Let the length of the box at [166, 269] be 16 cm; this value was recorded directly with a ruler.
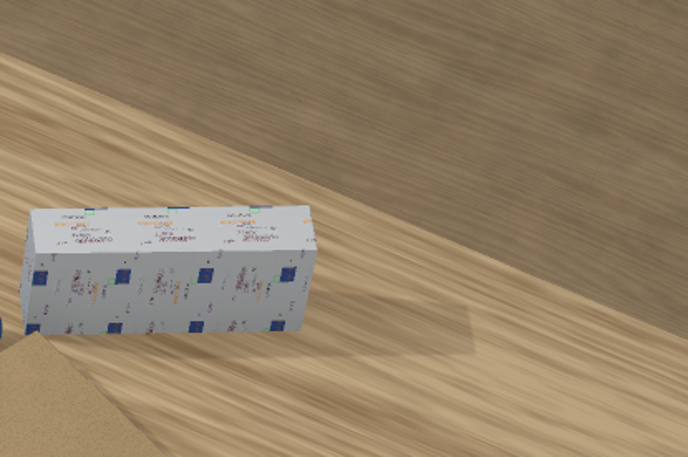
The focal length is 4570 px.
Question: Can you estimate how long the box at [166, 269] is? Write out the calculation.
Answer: Actual size = 16.0 cm (from the question)
So the length is 16.0 cm.
